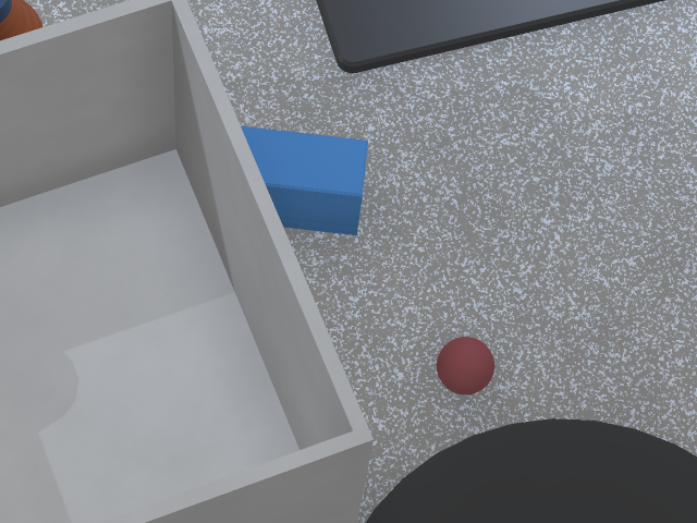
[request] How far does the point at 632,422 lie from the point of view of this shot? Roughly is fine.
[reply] Roughly 126 centimetres.
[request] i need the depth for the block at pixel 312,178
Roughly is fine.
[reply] Roughly 125 centimetres.
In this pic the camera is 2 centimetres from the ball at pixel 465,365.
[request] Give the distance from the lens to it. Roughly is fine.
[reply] It looks closer to 124 centimetres, so I'd double-check that 2 centimetres.
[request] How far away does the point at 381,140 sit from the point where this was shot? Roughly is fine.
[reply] Roughly 133 centimetres.
